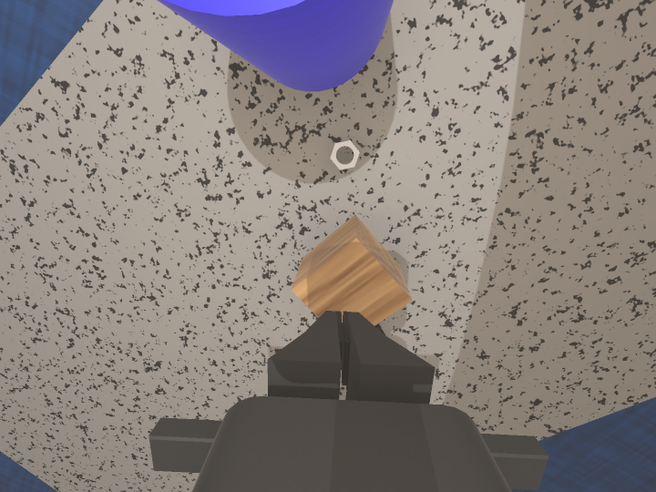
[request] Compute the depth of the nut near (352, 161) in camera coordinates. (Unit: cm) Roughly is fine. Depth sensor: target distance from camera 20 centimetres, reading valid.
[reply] 20 centimetres.
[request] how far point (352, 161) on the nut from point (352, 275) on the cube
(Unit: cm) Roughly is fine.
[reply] Approximately 8 centimetres.
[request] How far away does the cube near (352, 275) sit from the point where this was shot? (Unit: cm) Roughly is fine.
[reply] Approximately 18 centimetres.
